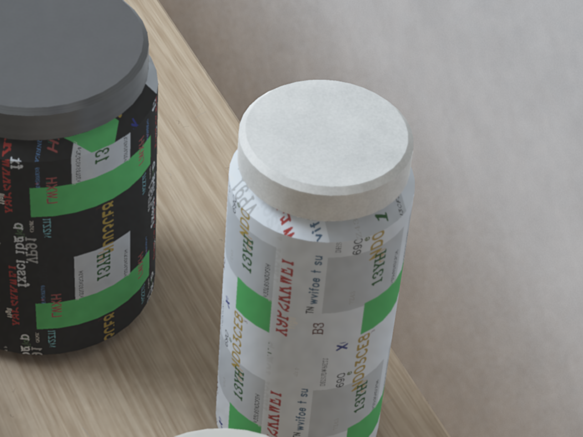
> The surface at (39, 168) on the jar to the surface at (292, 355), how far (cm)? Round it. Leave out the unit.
11
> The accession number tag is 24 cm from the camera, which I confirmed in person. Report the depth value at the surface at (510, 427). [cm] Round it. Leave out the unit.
103
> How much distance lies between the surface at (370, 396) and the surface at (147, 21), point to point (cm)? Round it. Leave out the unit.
29
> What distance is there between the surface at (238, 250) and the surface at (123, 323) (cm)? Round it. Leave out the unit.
12
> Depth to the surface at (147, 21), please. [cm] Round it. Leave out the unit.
84
